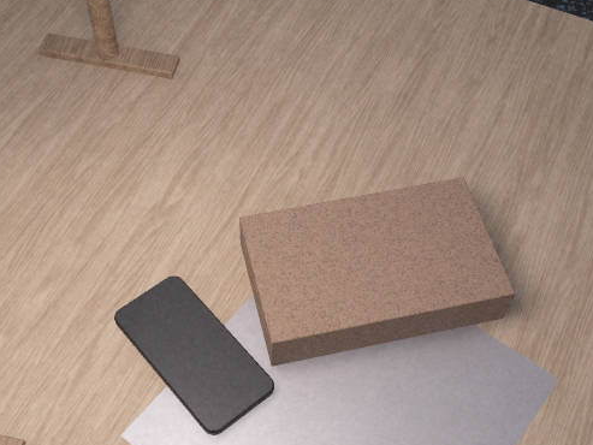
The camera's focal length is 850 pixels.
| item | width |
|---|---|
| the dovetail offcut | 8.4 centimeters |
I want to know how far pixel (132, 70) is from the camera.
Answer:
The depth is 98.7 centimeters.
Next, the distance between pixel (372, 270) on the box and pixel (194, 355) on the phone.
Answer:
Just about 18.2 centimeters.
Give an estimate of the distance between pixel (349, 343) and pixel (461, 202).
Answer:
18.2 centimeters
